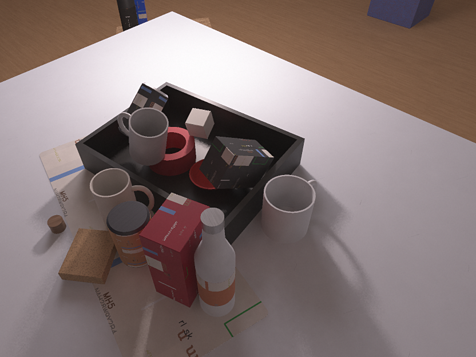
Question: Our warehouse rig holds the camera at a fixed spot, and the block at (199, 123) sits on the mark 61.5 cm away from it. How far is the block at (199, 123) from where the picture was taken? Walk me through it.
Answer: Distance ≈ 61.5 cm (given)
So the depth is 61.5 cm.
